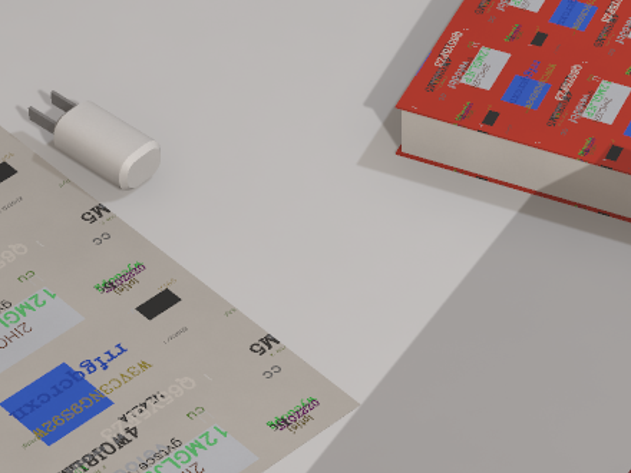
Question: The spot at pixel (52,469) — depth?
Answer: 1.25 meters

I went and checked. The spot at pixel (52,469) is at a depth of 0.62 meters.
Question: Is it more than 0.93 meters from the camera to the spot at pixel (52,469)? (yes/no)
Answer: No

